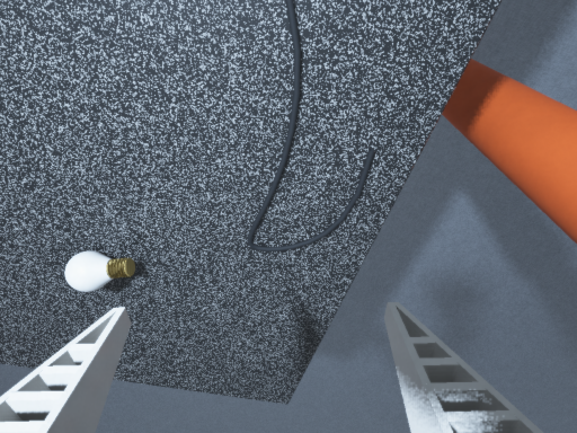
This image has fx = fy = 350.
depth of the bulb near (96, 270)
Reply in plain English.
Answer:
Approximately 29.2 centimeters.
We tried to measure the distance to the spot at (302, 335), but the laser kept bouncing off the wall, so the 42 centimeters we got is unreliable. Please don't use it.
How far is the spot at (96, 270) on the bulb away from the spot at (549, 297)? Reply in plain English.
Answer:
198 centimeters
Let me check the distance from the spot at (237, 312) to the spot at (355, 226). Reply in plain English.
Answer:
Around 15.7 centimeters, point to point.
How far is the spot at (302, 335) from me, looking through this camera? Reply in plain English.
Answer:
It's roughly 38.3 centimeters from the lens.
